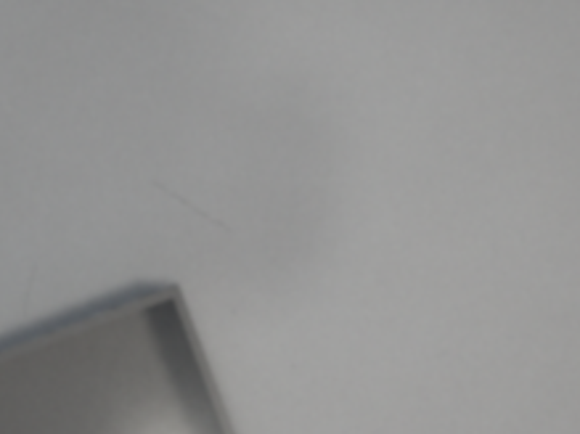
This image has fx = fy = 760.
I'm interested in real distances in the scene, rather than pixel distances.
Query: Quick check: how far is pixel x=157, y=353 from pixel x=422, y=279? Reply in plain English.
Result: A string stretched from pixel x=157, y=353 to pixel x=422, y=279 would measure 10.9 centimetres.
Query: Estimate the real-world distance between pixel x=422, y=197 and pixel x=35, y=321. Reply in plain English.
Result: Measured point to point, pixel x=422, y=197 and pixel x=35, y=321 are 16 centimetres apart.
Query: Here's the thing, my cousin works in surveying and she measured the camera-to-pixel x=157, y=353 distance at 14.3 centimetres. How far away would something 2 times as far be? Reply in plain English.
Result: That comes to 28.6 centimetres.
